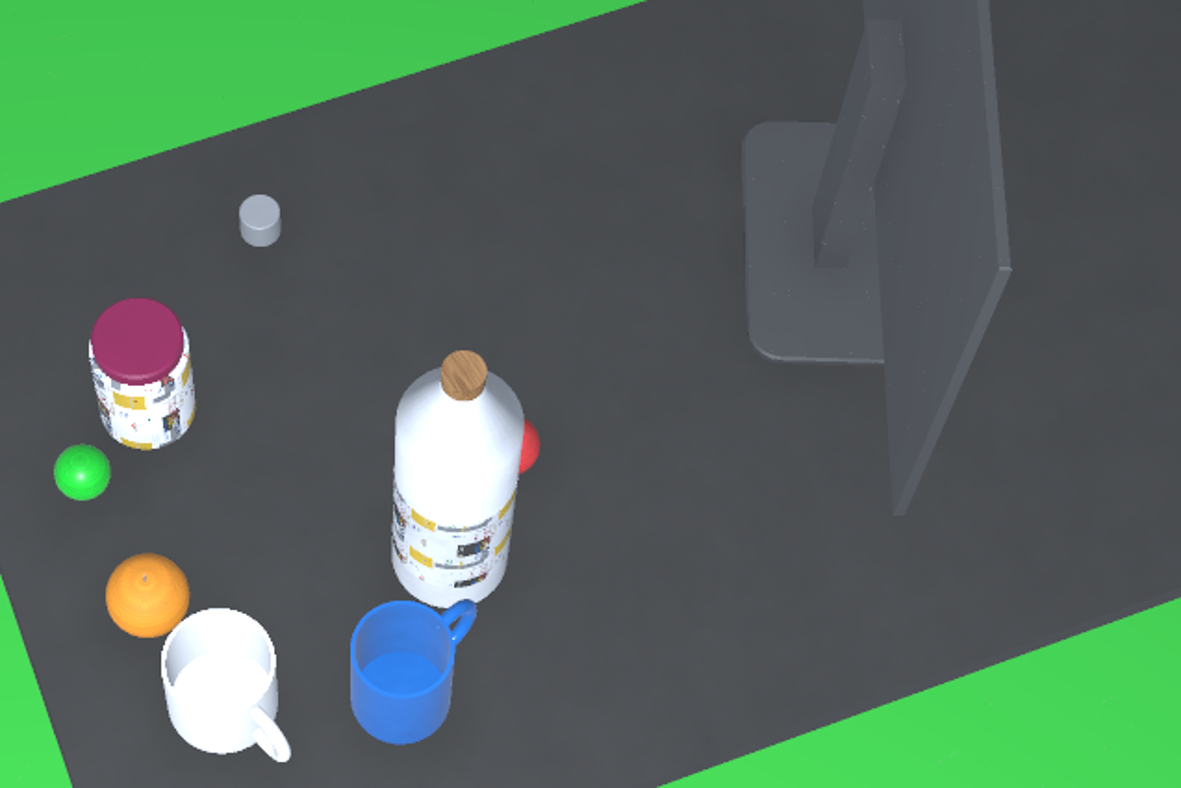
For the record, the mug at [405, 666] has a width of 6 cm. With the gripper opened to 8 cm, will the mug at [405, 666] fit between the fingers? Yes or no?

yes

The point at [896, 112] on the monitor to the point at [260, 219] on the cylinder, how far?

40 cm

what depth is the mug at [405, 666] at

163 cm

